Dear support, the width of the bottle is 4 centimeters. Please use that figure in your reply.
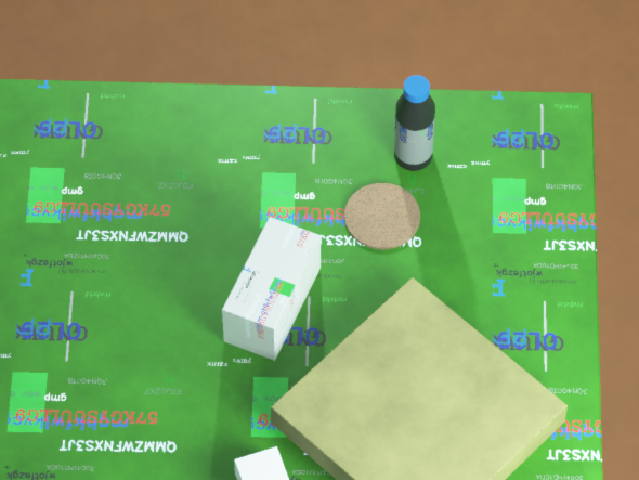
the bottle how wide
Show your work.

Physical size = 4.0 cm (from the question)
No estimate is needed, so the answer is 4.0 cm.
